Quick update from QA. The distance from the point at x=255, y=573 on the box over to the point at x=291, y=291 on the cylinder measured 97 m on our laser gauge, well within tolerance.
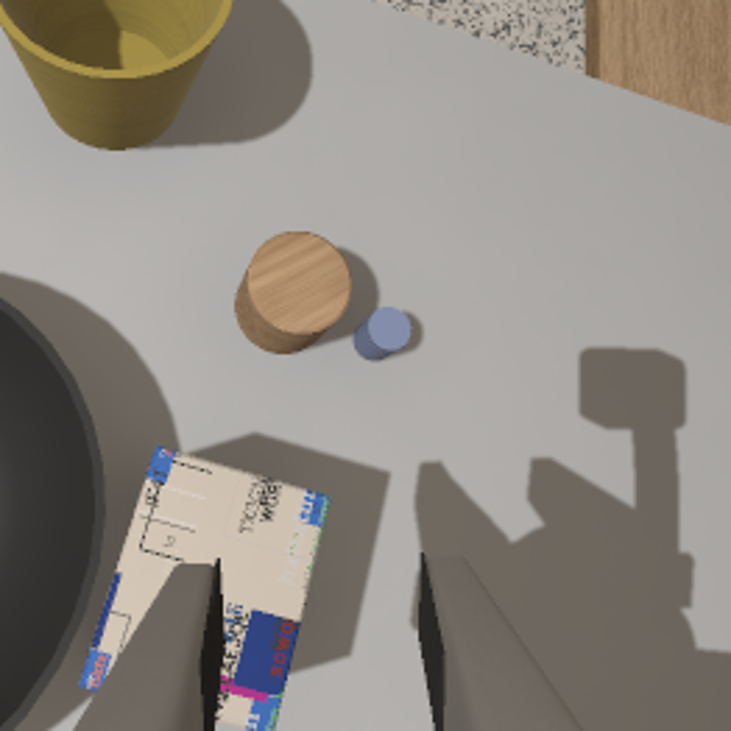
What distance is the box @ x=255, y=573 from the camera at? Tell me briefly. Its depth is about 243 millimetres.
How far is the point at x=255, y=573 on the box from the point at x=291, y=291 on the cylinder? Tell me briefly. I think there's been a mix-up: it looks like 97 millimetres, not 97 m.
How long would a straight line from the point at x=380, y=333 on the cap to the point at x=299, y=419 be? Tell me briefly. It's about 46 millimetres.
